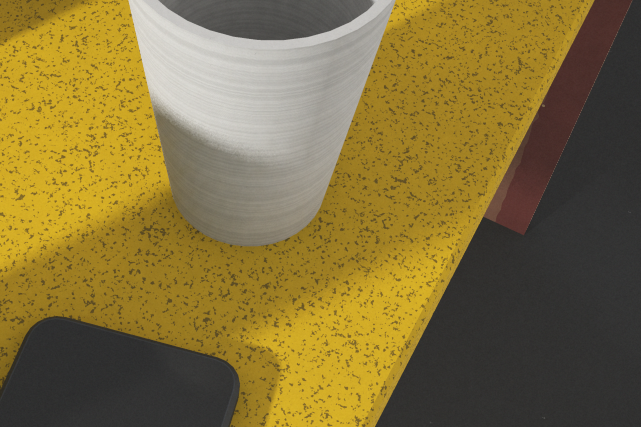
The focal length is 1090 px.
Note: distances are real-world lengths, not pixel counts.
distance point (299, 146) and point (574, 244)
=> About 1025 mm, straight-line.
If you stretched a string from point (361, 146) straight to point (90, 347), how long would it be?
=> ~125 mm
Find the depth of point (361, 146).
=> Roughly 395 mm from the viewpoint.
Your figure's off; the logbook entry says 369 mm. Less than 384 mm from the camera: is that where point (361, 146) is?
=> yep
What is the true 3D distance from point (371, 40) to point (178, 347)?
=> It comes to 107 mm.
